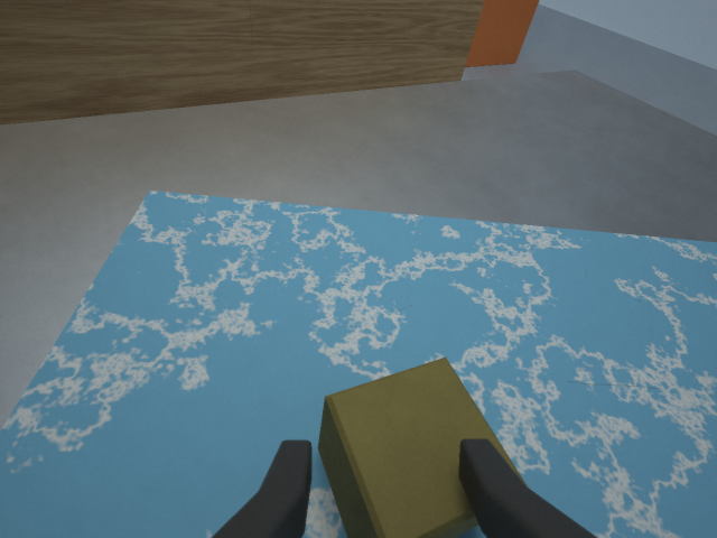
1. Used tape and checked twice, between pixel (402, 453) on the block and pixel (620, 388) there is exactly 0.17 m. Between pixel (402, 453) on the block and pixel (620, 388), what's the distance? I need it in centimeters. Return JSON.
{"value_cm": 17}
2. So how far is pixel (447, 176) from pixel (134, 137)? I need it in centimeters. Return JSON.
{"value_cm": 29.3}
